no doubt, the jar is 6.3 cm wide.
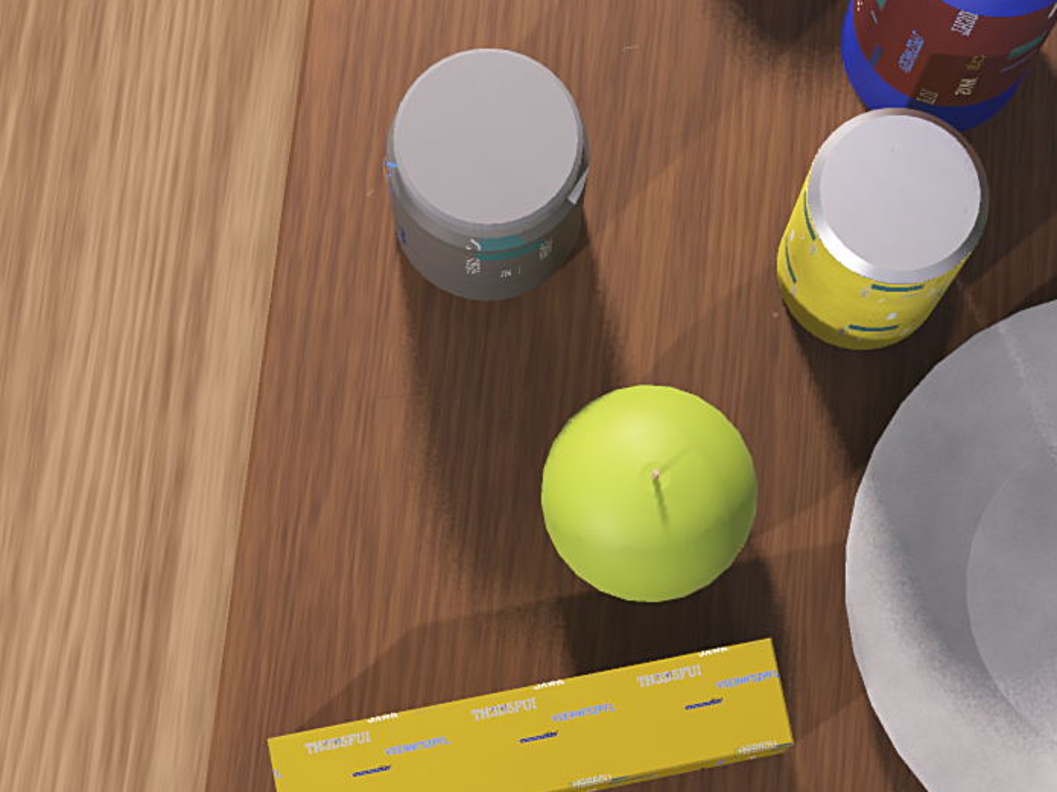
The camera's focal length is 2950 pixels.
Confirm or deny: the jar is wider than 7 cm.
No.
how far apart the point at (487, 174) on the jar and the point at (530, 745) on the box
Around 18.4 cm.
